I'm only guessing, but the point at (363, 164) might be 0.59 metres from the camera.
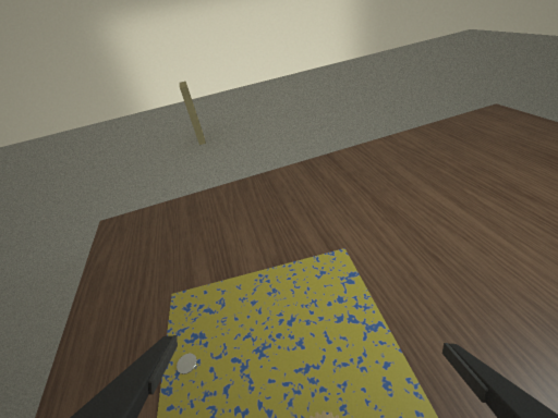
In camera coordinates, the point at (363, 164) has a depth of 0.633 metres.
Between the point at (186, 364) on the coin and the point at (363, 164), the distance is 0.487 metres.
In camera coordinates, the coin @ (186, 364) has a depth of 0.342 metres.
